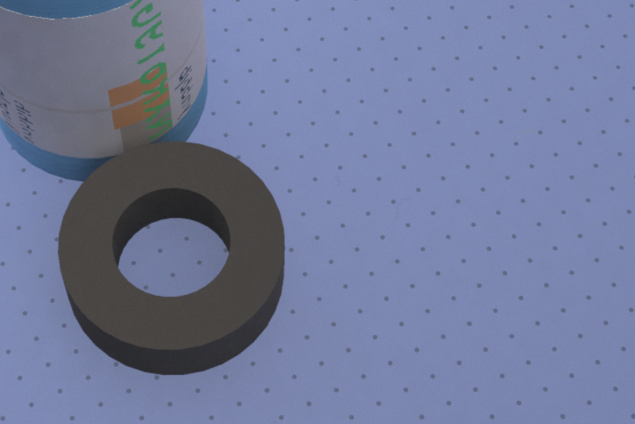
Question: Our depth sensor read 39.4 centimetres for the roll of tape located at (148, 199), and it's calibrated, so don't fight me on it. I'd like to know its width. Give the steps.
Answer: Distance from the camera = 39.4 cm (given)
Opposite edges: (59, 258), (284, 258)
Size in the image = 284 - 59 = 225 px
Focal length ~ 1470 px
Physical size = distance from the camera * size in the image / focal length = 39.4 * 225 / 1470 = 6.0 cm
